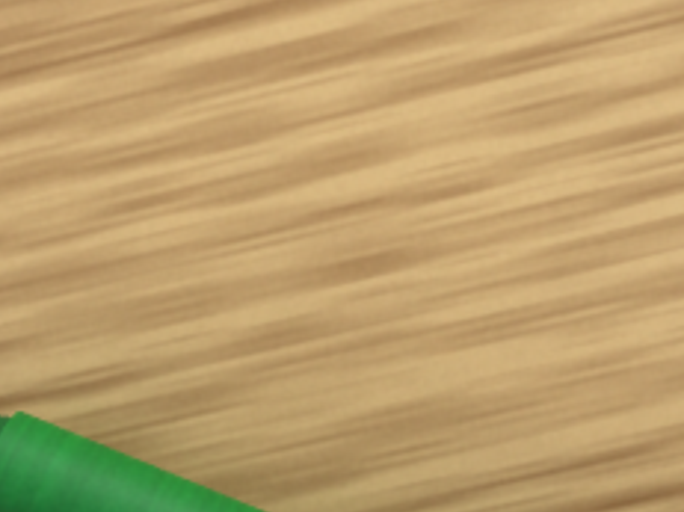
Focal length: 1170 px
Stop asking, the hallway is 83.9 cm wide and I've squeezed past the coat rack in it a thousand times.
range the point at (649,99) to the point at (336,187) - 3.1 cm
